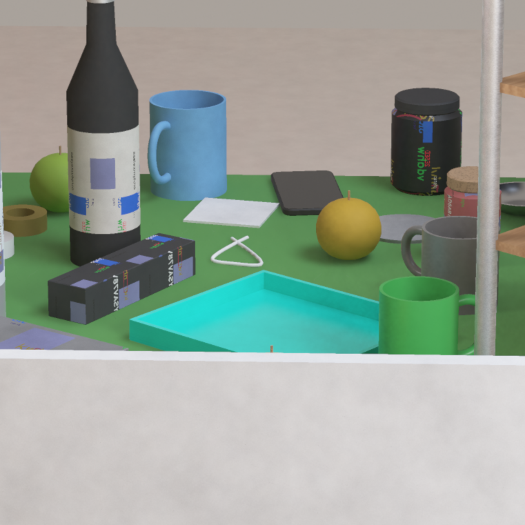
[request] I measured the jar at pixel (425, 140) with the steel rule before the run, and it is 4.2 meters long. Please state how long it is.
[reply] I think there's been a mix-up: it looks like 0.13 meters, not 4.2 meters.
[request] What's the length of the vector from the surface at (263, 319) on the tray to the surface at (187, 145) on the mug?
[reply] About 0.43 meters
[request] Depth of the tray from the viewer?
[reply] About 2.62 meters
